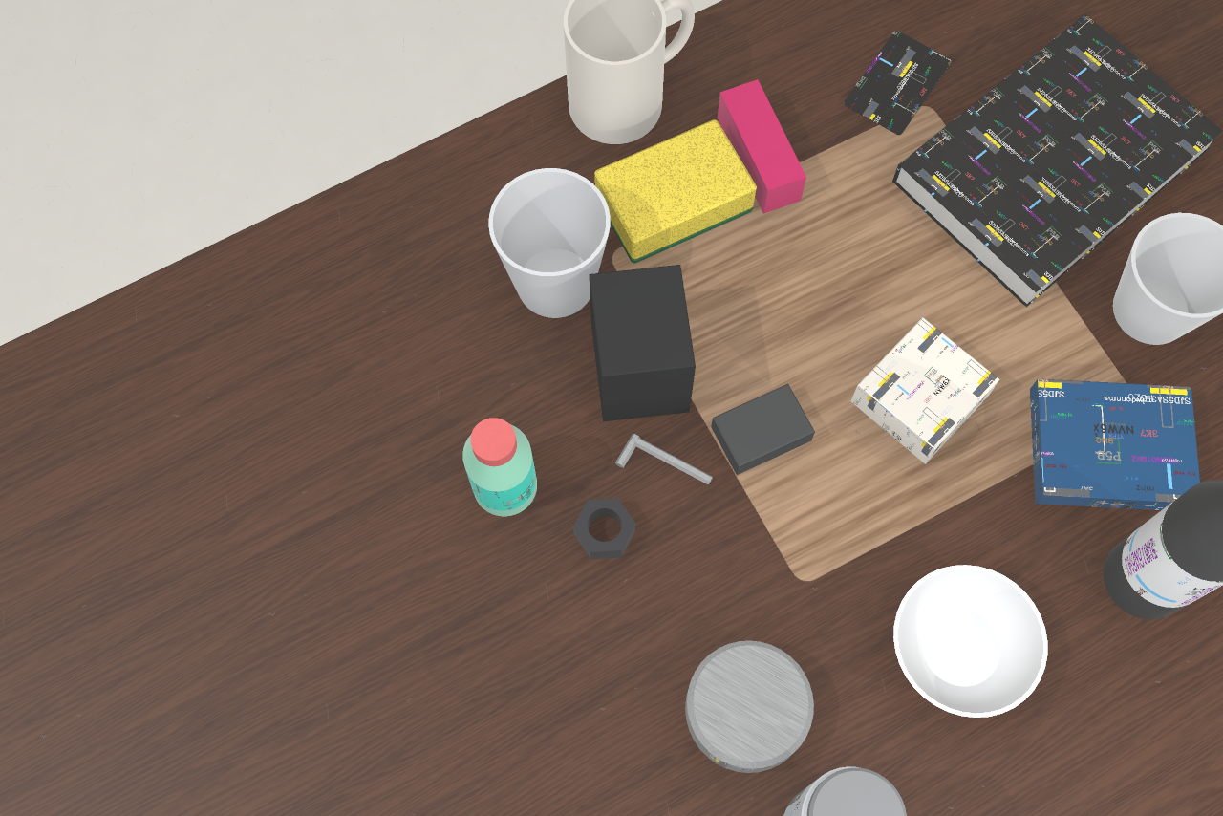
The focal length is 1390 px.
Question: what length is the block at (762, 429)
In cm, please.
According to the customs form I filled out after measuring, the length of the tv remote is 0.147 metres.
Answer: 6.6 centimetres.

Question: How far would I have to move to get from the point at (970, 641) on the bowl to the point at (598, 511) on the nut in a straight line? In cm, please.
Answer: 27.6 centimetres.

